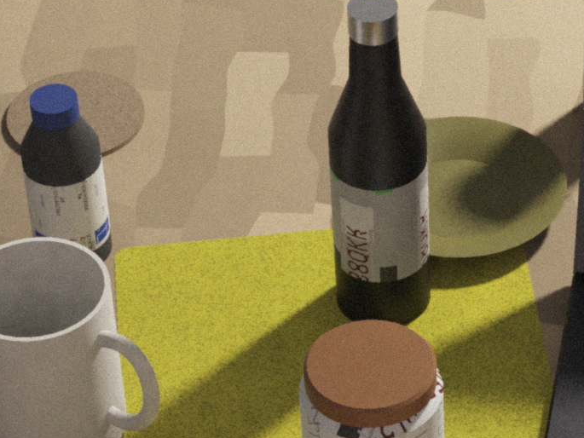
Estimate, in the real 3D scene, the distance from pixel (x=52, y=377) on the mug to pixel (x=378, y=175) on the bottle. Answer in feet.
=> Around 0.8 ft.
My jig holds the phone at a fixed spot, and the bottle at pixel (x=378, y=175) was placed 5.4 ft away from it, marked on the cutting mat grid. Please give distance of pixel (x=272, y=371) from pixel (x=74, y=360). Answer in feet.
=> I get 0.5 ft.
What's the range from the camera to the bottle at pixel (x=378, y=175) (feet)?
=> The answer is 5.4 ft.
